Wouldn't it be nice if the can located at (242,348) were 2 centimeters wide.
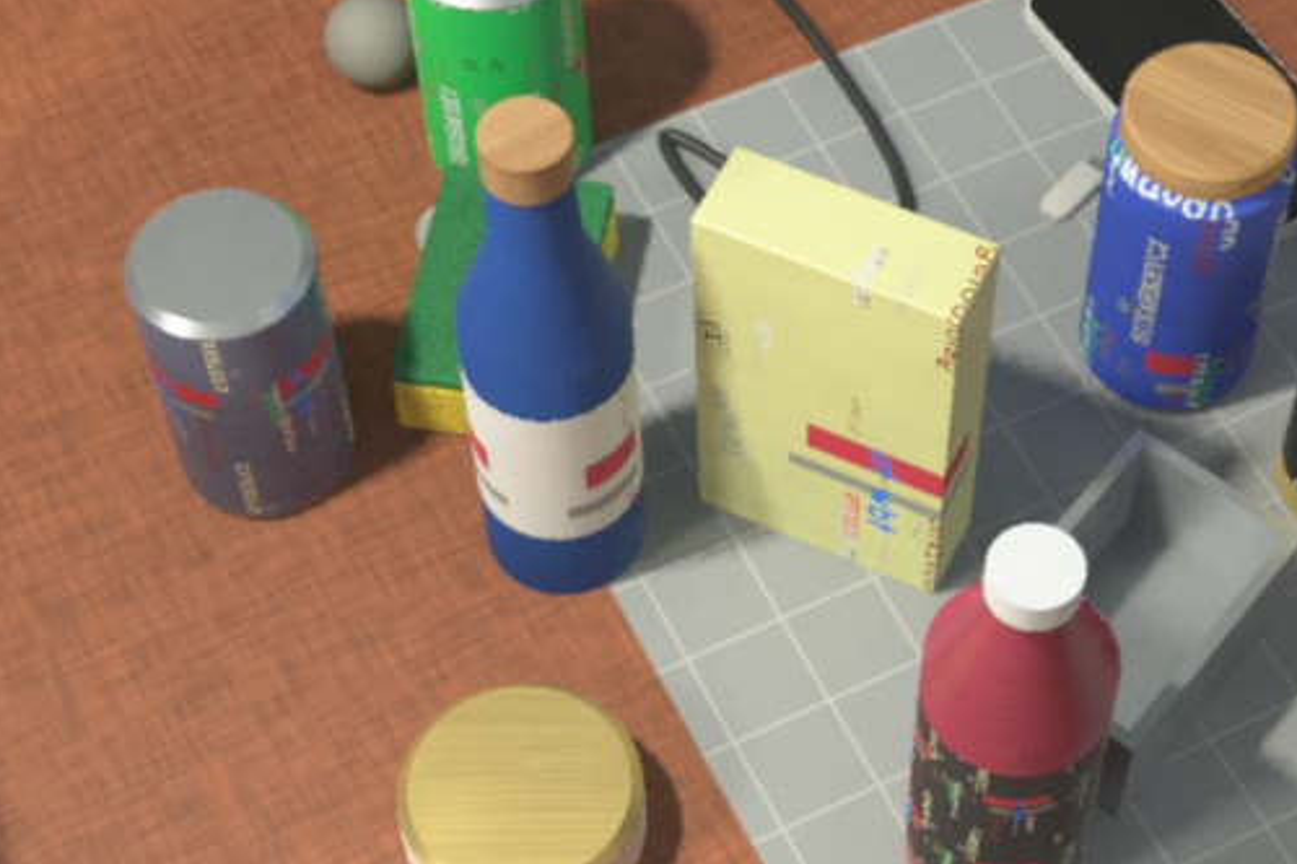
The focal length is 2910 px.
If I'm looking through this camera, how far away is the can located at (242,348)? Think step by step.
True size ≈ 6.4 cm
Edge pixels: (153, 379), (329, 324)
Size in pixels = √((329 − 153)² + (379 − 324)²) = 184 px
Depth = focal length × true size / size in pixels = 2910 × 6.4 / 184 = 101.2 cm
